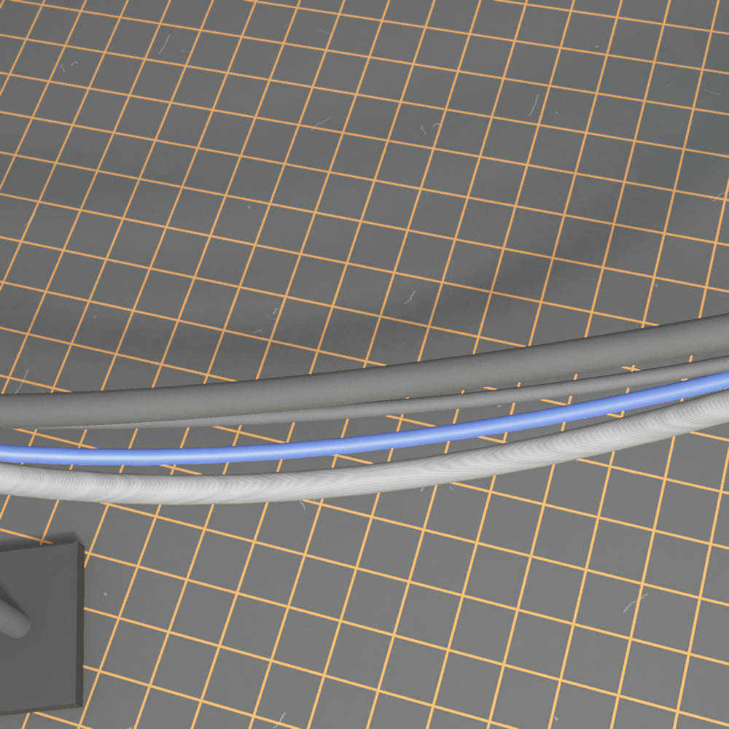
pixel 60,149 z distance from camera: 29.6 in.
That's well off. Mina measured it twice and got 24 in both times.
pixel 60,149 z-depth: 24 in.
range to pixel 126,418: 12.4 in.
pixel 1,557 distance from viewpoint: 20.3 in.
